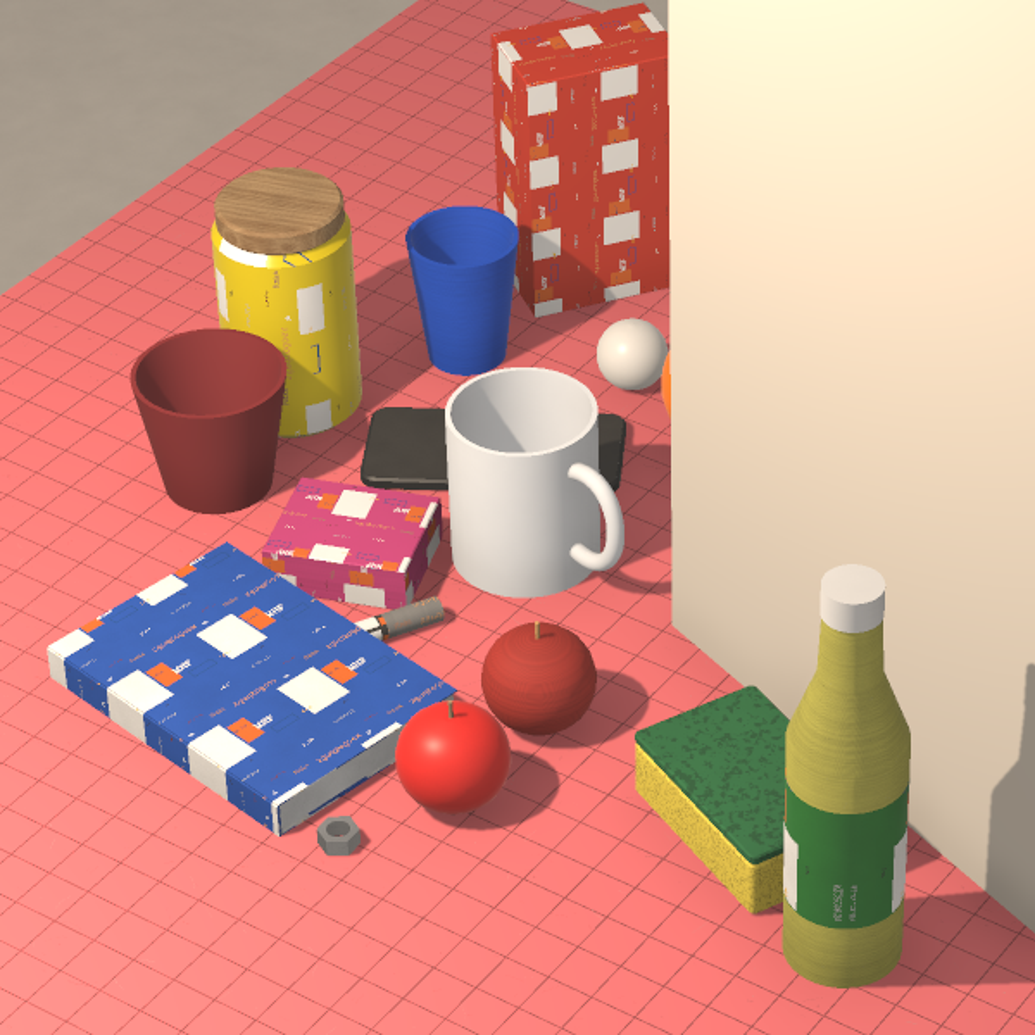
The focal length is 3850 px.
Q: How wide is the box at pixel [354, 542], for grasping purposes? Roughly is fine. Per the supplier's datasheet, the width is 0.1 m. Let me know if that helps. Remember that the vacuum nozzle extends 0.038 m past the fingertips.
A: 0.1 m wide.
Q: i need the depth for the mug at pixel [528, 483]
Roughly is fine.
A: It's 2.3 m away.
